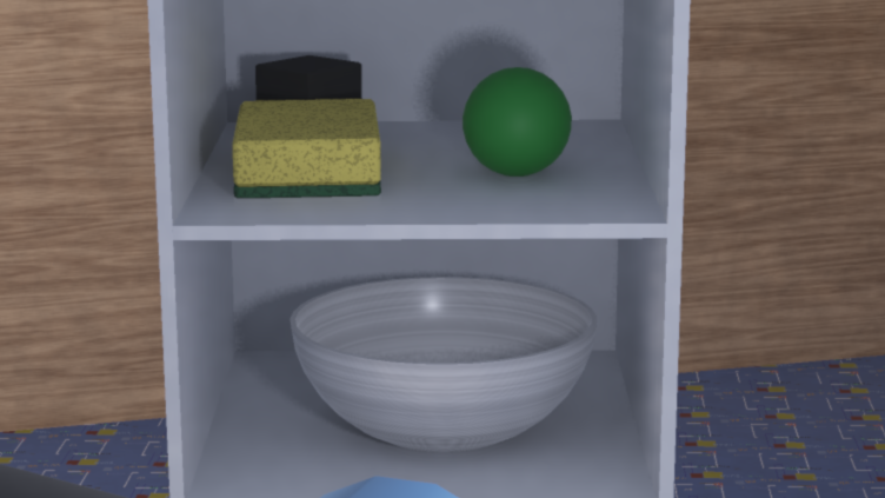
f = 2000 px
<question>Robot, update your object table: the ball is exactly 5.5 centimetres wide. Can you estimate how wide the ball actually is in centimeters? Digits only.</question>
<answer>5.5</answer>
